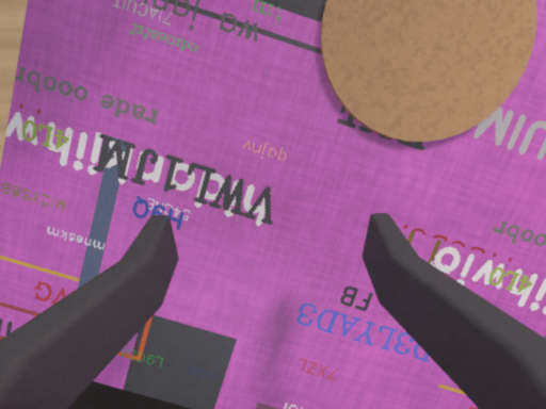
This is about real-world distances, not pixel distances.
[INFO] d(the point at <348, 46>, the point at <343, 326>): 14.1 cm.
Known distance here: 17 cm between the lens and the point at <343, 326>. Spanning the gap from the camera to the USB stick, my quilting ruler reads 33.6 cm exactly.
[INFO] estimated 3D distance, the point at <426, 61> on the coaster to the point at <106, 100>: 15.1 cm.
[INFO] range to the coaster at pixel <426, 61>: 14.3 cm.
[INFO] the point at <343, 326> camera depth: 17 cm.
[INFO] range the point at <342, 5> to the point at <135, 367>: 21.3 cm.
